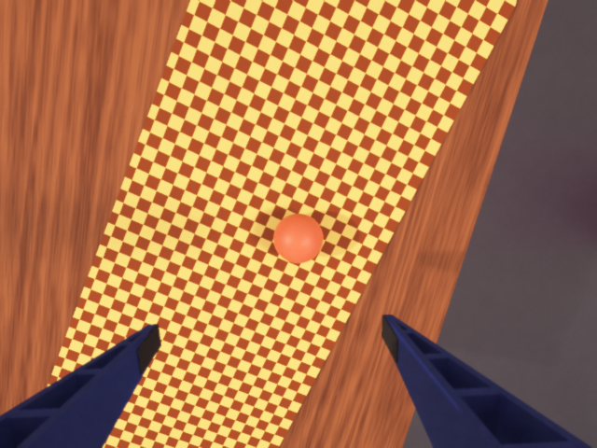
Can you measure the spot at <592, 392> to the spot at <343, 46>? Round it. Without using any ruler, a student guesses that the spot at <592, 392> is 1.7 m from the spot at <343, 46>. 1.92 m
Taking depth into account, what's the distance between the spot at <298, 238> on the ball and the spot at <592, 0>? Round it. 1.53 m
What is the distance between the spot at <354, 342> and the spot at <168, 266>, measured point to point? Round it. 0.2 m
